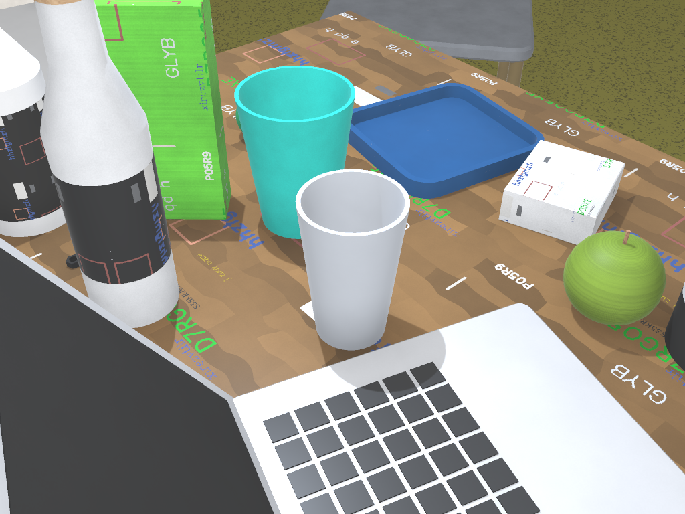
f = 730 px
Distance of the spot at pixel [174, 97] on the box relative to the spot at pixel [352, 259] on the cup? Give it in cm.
Approximately 19.4 centimeters.
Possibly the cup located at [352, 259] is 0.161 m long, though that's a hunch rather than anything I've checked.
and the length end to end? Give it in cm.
Approximately 11.4 centimeters.
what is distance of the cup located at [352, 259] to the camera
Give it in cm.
Approximately 41.6 centimeters.
